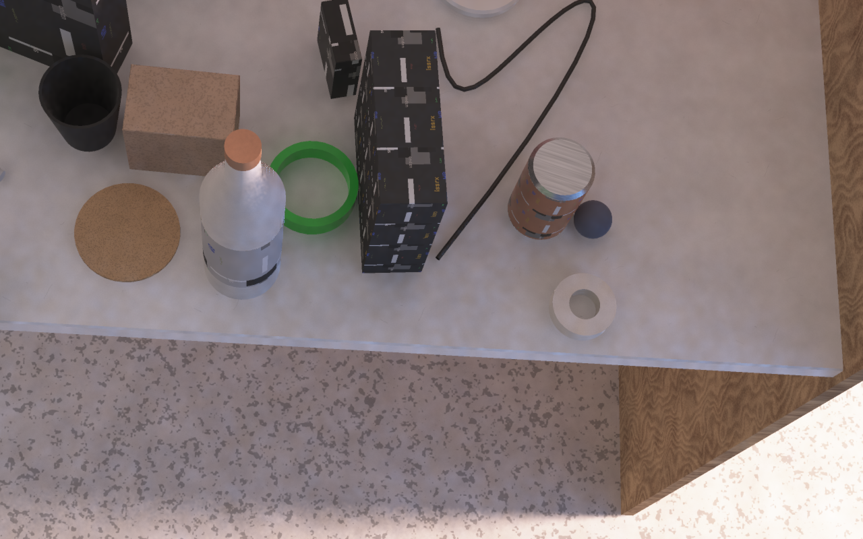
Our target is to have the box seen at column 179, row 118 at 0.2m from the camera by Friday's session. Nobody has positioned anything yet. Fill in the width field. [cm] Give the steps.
Distance ≈ 138.1 cm
Edges: (124, 116), (238, 127)
Apparent span = √((238 - 124)² + (127 - 116)²) = 115 px
Focal length ≈ 1440 px
Real span = distance × apparent span / focal length = 138.1 × 115 / 1440 = 11.0 cm
